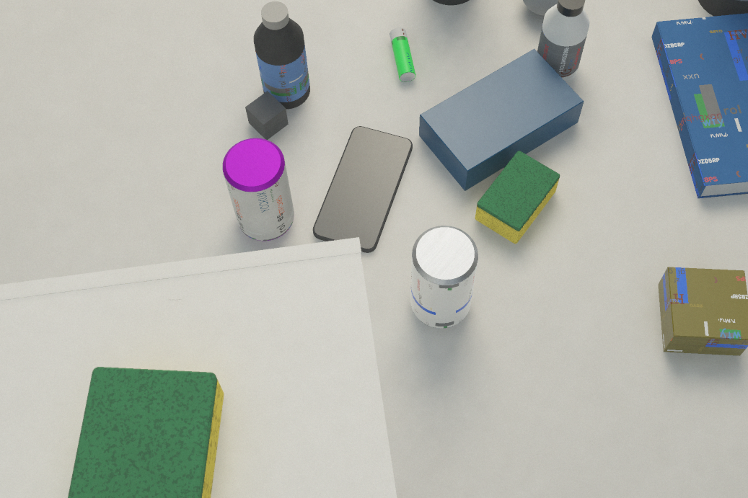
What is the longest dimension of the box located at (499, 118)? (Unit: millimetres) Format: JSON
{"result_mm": 176}
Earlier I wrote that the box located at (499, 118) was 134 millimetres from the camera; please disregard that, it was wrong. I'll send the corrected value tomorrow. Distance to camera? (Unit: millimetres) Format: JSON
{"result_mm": 1175}
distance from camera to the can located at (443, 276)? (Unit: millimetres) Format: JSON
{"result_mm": 999}
